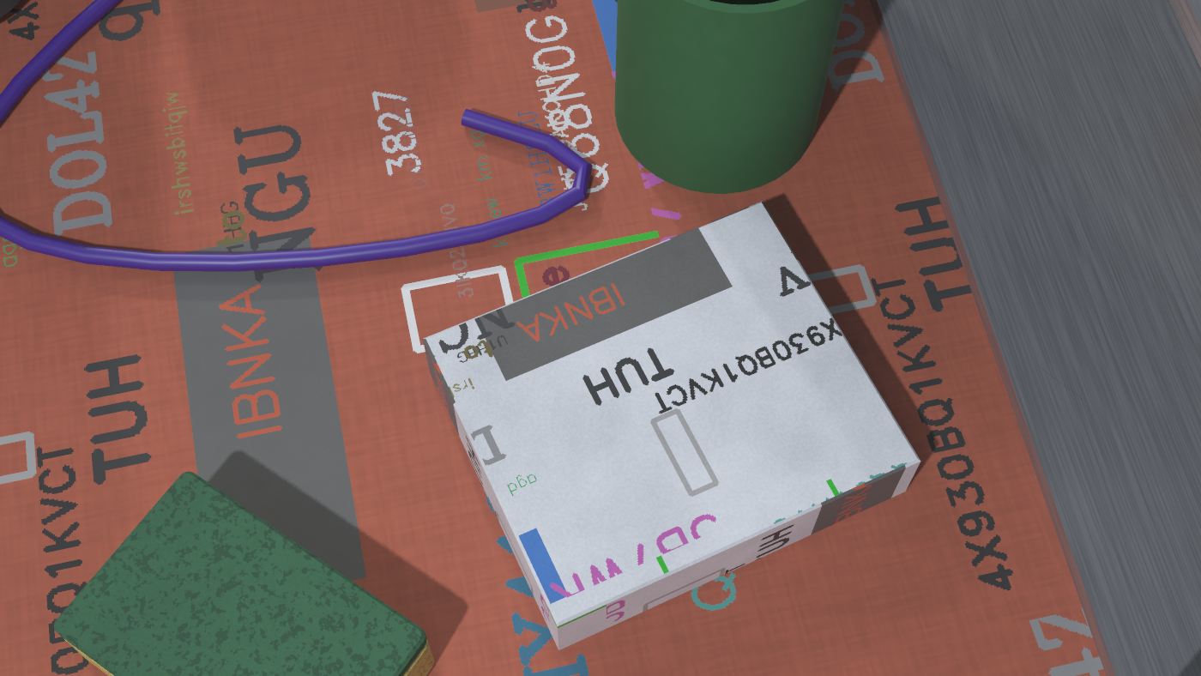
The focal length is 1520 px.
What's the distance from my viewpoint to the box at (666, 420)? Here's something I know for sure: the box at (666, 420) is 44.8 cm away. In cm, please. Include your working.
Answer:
Distance from the camera ~ 44.8 cm (as stated)
Answer: 44.8 cm
